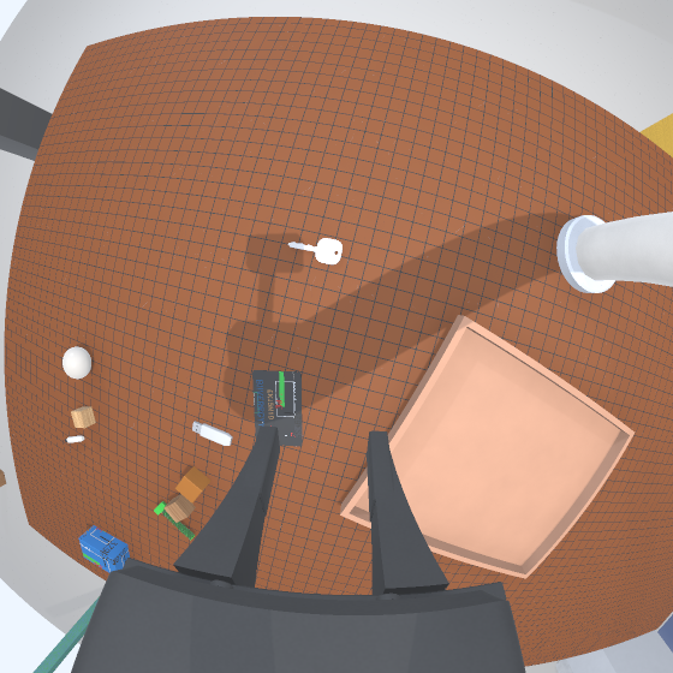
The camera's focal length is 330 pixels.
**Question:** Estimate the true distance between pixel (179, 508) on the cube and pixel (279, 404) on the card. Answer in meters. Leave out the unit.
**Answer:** 0.201

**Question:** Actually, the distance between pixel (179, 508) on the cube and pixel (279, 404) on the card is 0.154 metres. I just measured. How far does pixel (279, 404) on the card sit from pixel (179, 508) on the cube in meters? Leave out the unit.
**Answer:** 0.154

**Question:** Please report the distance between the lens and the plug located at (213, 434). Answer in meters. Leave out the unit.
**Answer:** 0.273

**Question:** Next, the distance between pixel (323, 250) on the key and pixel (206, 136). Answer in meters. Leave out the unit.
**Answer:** 0.159

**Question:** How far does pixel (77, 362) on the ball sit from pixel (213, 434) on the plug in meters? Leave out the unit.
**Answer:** 0.157

